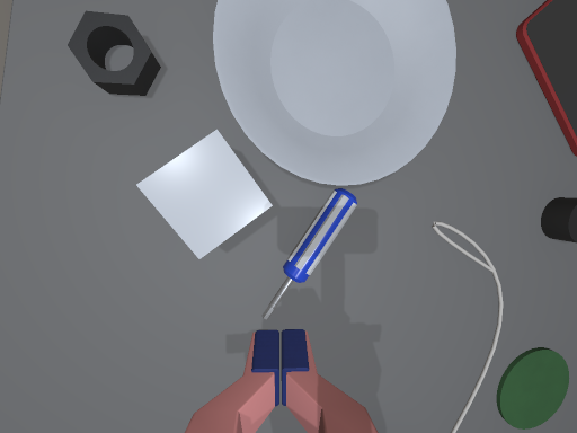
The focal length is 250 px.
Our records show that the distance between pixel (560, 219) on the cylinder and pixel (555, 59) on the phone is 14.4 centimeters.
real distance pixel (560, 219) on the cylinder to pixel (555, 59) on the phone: 14.4 centimeters
